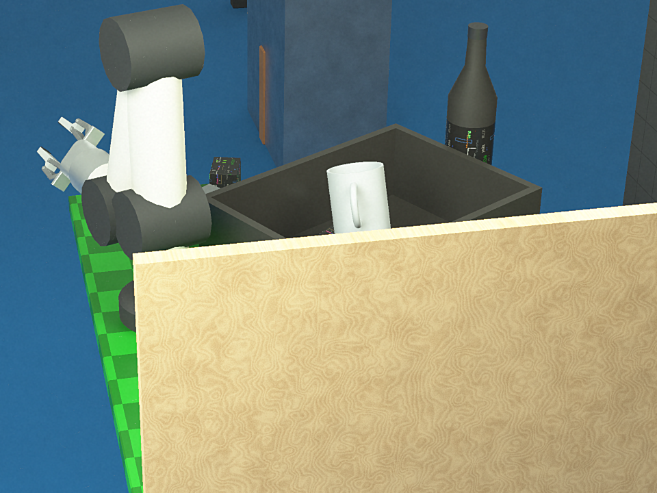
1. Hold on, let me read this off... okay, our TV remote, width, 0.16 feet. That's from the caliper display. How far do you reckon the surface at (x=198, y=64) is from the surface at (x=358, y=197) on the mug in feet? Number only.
1.1
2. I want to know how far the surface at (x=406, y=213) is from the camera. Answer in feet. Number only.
7.6
